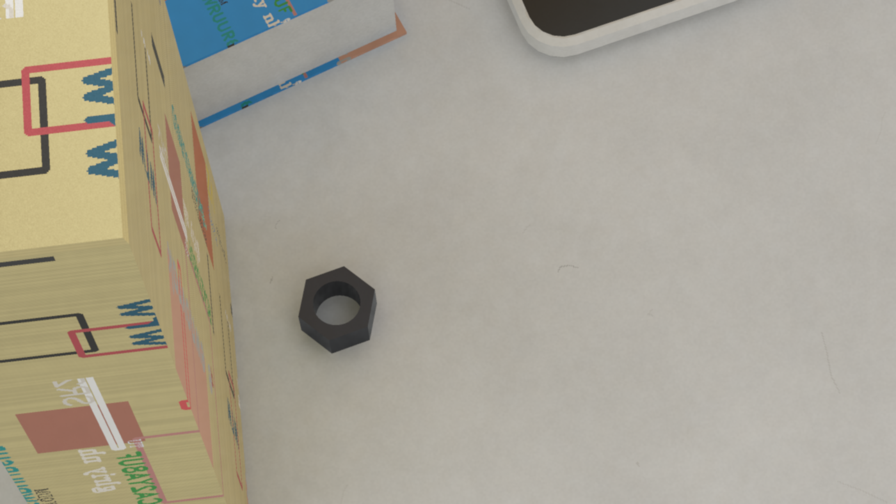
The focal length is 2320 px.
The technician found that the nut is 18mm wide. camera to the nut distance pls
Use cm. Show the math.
Physical size = 1.8 cm (your figure)
Endpoints: (299, 323), (375, 296)
Size in the image = √((375 - 299)² + (323 - 296)²) = 81 px
Depth = focal length · physical size / size in the image = 2320 · 1.8 / 81 = 51.6 cm
